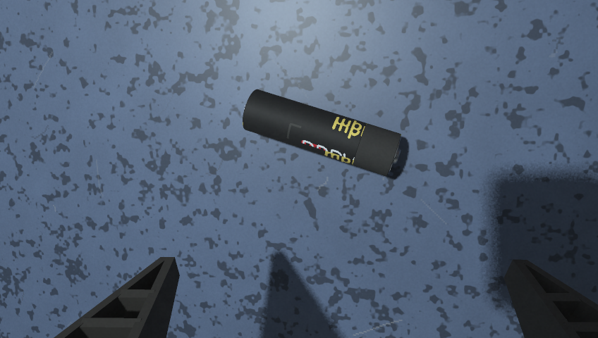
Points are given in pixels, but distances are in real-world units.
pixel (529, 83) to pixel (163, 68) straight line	12.3 centimetres
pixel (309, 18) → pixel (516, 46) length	6.5 centimetres
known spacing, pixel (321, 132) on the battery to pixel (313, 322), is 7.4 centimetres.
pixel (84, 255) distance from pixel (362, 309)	11.6 centimetres
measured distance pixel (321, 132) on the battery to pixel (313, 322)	7.4 centimetres
